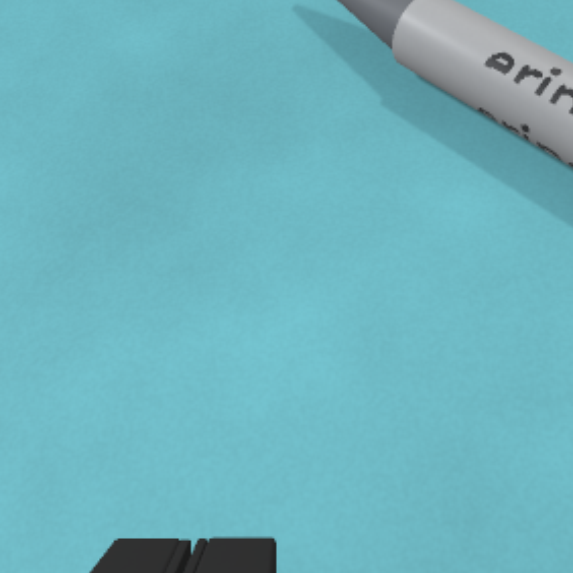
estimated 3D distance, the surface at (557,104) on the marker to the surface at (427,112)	2.6 centimetres
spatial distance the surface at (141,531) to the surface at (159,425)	1.4 centimetres
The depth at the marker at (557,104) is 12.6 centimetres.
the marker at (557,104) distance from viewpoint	12.6 centimetres
